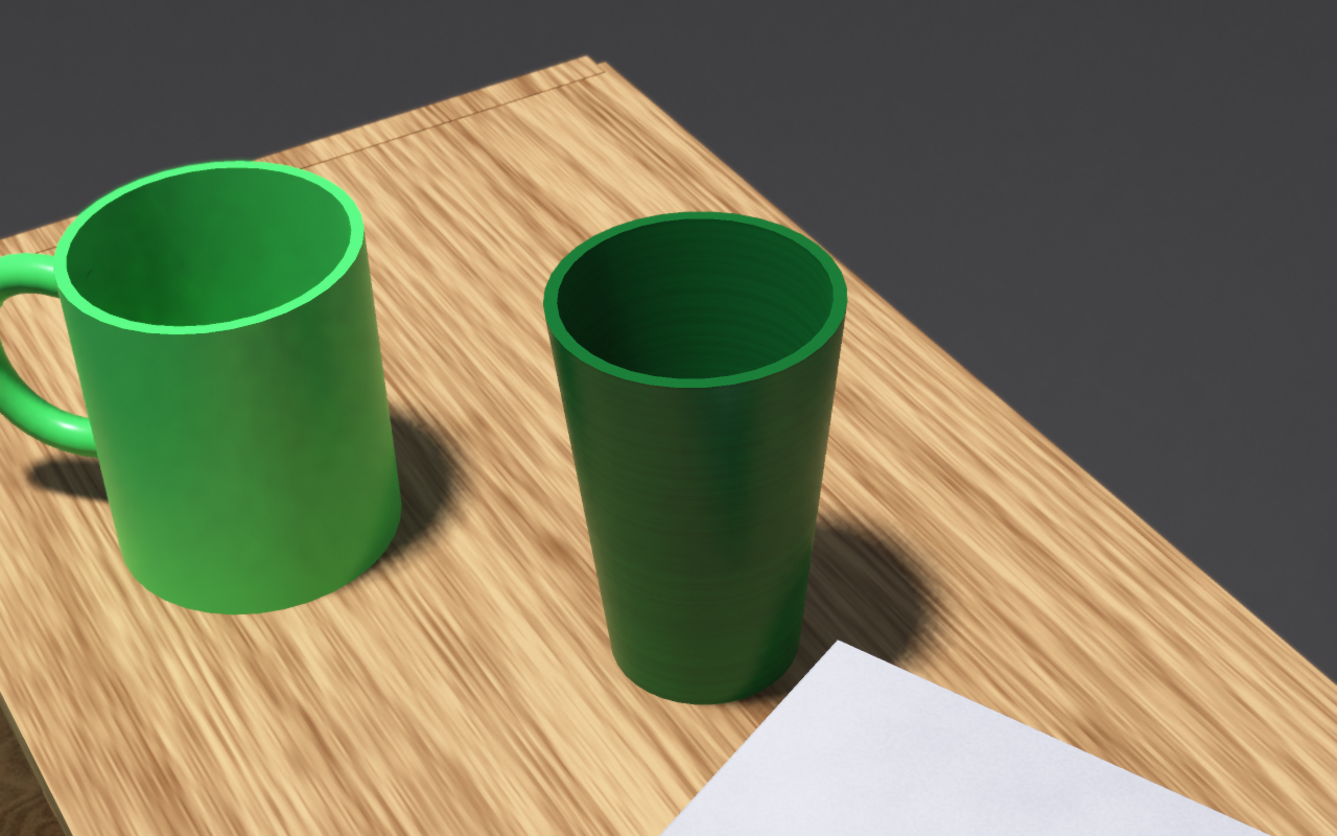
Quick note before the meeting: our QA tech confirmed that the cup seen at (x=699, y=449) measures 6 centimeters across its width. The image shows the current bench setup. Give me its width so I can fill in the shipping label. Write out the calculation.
True span ≈ 6.0 cm (as stated)
No estimate is needed, so the answer is 6.0 cm.
